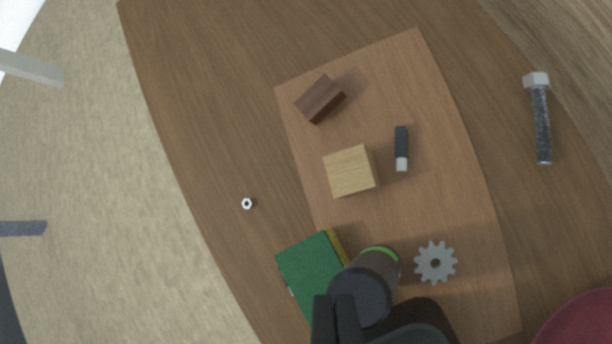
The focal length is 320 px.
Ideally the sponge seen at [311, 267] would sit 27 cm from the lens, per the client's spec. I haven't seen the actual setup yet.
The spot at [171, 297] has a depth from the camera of 159 cm.
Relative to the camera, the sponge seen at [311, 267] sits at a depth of 35 cm.
